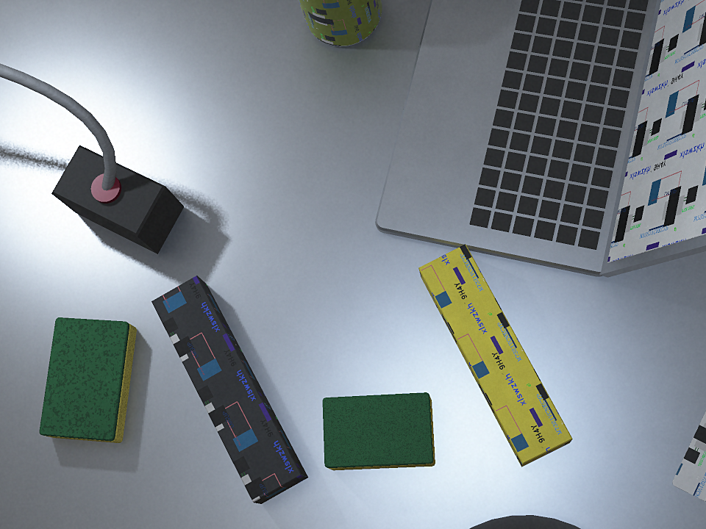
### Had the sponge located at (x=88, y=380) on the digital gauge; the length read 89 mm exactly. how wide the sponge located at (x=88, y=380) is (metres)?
0.062m wide.

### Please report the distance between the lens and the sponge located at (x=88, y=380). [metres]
The camera is 0.818m from the sponge located at (x=88, y=380).

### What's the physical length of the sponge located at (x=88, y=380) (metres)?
0.089m, going by the figure you gave.

